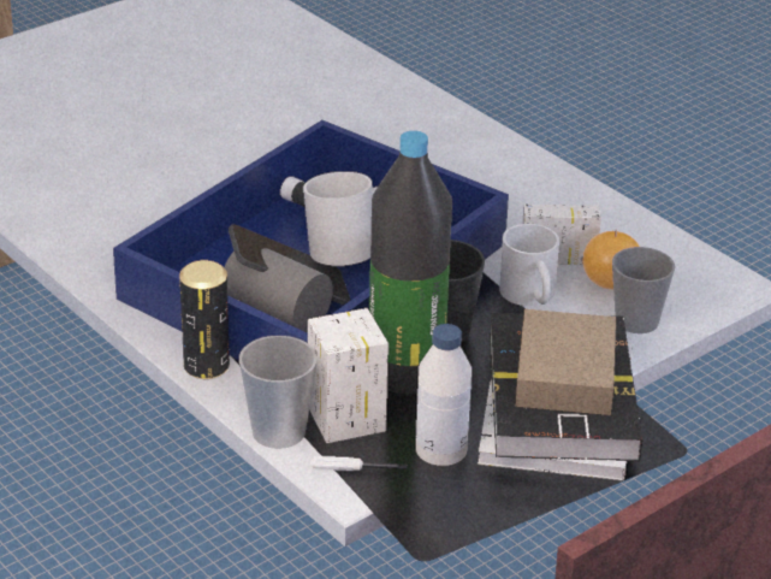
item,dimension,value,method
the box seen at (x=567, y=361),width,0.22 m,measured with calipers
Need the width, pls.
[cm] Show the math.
Physical size ~ 22.0 cm (given)
No estimate is needed, so the answer is 22.0 cm.
